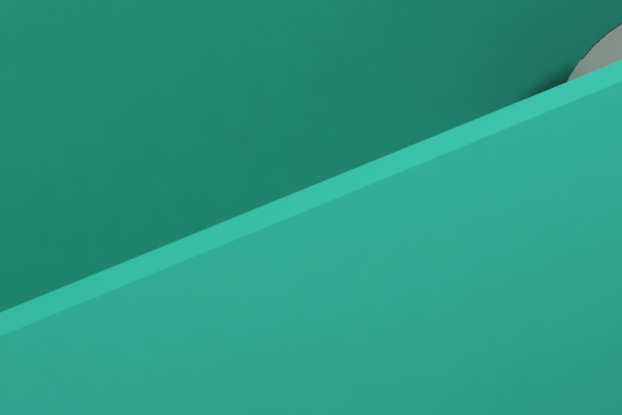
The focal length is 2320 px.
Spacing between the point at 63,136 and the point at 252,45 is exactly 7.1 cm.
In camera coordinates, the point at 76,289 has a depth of 49.2 cm.
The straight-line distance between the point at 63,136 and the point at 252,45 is 7.1 cm.
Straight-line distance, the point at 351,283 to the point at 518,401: 6.3 cm.
